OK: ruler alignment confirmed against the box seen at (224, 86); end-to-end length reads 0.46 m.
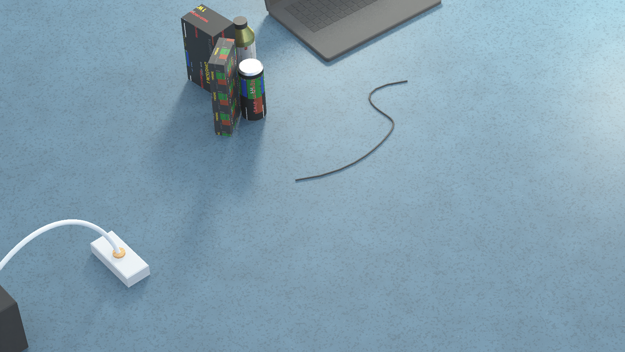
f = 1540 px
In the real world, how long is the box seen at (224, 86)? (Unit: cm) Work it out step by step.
Real span: about 46.0 cm (from the question)
No estimate is needed, so the answer is 46.0 cm.
